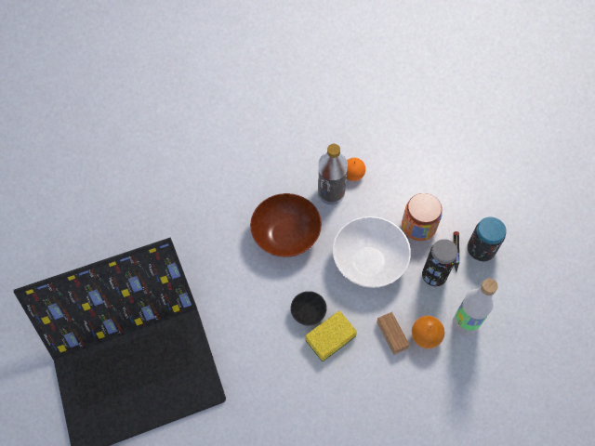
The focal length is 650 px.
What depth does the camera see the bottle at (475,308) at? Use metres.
1.34 meters
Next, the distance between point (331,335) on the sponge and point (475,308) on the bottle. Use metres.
0.32 meters
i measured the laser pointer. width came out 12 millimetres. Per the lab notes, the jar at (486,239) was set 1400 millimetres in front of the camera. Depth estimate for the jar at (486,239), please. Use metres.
1.4 meters
